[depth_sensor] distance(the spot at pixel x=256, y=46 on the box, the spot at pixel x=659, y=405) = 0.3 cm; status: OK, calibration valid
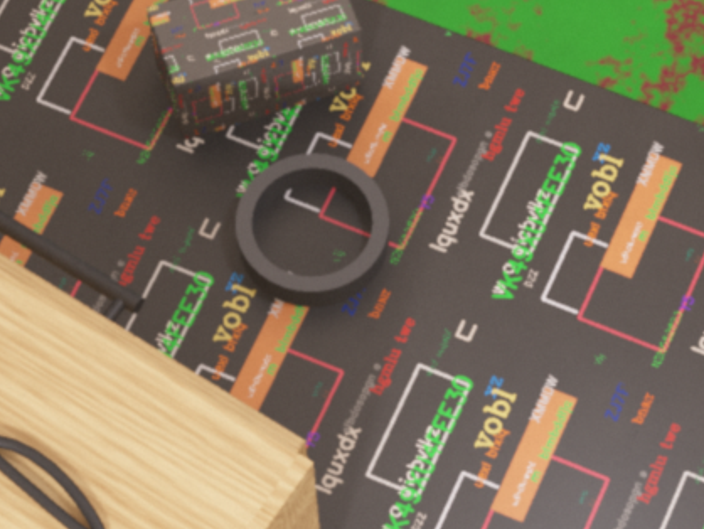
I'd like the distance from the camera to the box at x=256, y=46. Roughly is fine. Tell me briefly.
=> It's roughly 1.7 m from the lens.
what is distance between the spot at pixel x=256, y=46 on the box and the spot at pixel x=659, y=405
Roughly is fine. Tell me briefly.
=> 0.3 cm can't be right. It looks like about 0.3 m.
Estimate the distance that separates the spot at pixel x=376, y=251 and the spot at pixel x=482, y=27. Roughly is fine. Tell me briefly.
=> I'd say 0.9 m.
